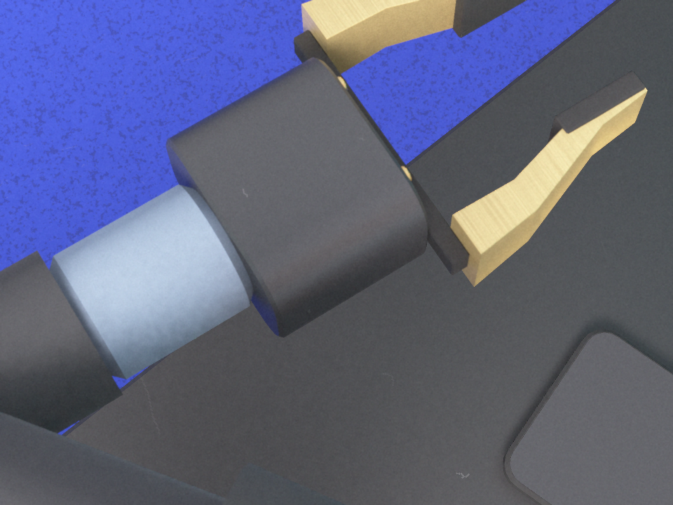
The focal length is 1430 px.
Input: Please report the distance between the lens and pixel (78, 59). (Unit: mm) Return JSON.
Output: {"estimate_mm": 1420}
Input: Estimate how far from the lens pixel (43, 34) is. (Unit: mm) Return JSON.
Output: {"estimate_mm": 1426}
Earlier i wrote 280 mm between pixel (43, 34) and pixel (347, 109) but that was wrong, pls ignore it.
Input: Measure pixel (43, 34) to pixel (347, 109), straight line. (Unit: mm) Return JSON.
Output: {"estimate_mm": 1075}
